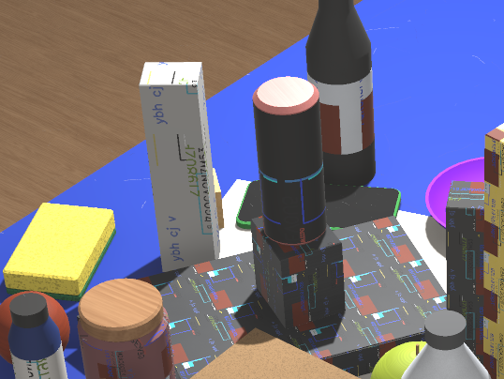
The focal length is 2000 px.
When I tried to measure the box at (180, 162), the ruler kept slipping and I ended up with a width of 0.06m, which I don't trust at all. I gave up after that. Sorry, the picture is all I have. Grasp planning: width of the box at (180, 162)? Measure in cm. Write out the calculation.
Depth ≈ 173.1 cm
Edge pixels: (150, 168), (210, 161)
Span in the image = √((210 - 150)² + (168 - 161)²) = 60 px
True span = depth · span in the image / focal length = 173.1 · 60 / 2000 = 5.2 cm
